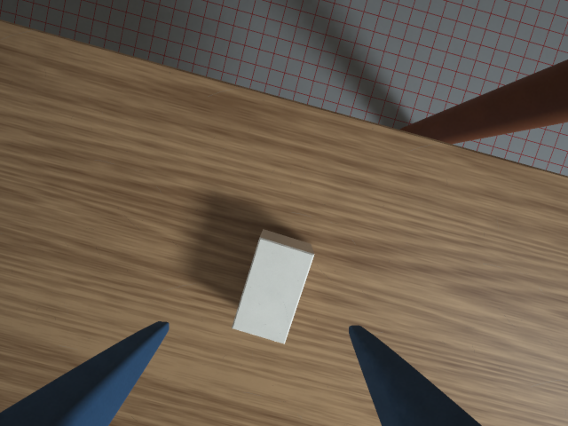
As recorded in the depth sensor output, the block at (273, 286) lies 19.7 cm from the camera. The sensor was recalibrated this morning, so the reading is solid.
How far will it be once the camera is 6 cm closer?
13.7 cm.
